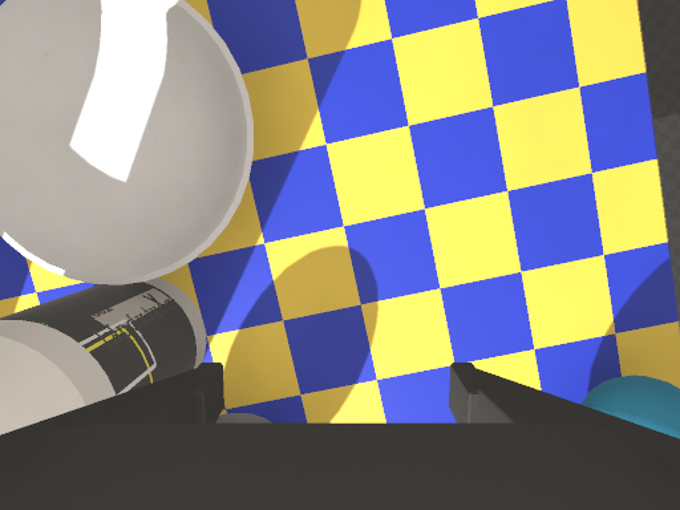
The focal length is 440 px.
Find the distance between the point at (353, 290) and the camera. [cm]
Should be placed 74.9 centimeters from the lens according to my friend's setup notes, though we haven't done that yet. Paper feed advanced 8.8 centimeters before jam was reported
The point at (353, 290) has a depth from the camera of 23.1 centimeters.
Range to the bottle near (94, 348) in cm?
The distance between the lens and the bottle near (94, 348) is 15 centimeters.
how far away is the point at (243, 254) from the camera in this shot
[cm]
In camera coordinates, the point at (243, 254) has a depth of 23 centimeters.
